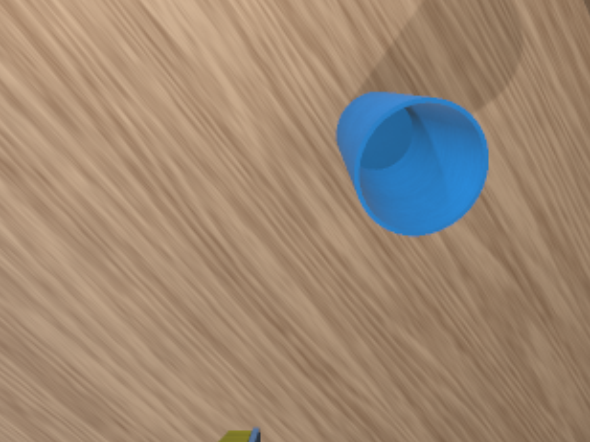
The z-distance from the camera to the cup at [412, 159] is 47 cm.
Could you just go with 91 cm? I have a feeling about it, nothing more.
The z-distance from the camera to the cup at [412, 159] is 47 cm.
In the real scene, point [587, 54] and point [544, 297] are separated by 21 cm, point to point.
